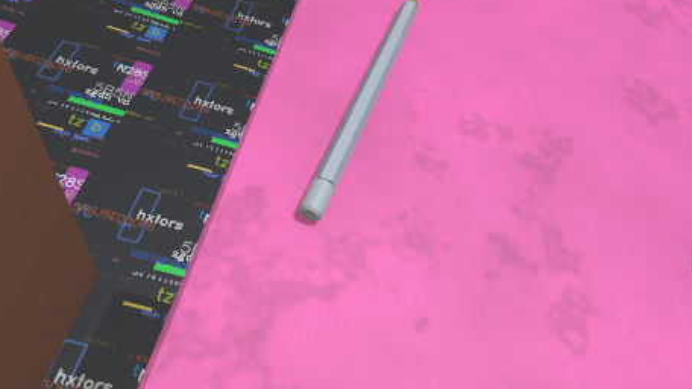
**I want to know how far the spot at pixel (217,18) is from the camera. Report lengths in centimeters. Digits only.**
145.8

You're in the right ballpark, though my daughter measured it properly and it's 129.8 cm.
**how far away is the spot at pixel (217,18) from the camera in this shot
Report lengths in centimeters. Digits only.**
129.8

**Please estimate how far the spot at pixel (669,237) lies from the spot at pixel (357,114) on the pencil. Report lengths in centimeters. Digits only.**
12.8

